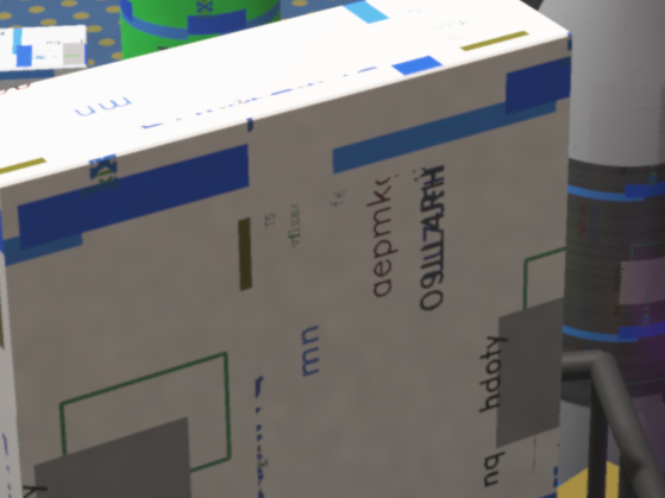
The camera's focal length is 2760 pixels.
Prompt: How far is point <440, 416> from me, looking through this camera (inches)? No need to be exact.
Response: 34 in

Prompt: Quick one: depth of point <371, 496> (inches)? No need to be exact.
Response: 34 in

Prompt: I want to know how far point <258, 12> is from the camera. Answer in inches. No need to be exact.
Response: 51 in

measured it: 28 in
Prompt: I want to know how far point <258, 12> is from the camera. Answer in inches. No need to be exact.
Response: 28 in

